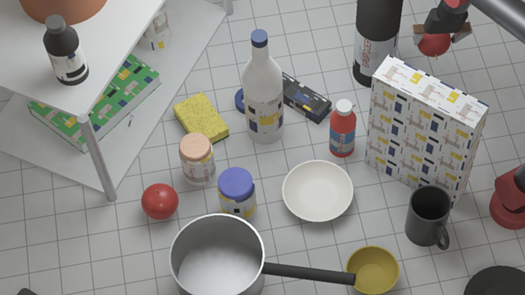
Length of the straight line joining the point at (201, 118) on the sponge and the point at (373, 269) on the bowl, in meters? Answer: 0.47 m
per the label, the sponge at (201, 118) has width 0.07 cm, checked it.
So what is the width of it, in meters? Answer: That 0.07 cm doesn't fit this picture. I'd estimate 0.07 m.
